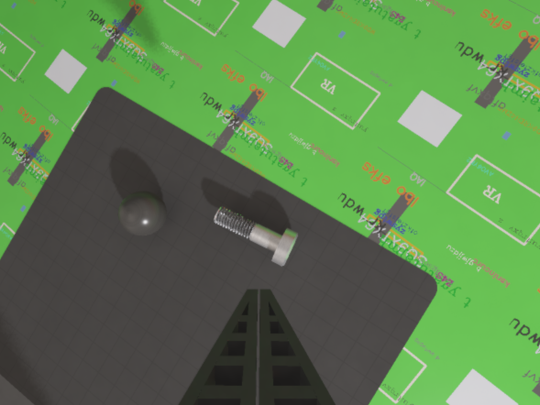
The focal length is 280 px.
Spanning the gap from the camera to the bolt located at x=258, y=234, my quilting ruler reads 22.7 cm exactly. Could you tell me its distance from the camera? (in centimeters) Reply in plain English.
It's 22.7 cm away.
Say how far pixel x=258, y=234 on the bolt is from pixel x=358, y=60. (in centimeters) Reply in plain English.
It comes to 17.7 cm.
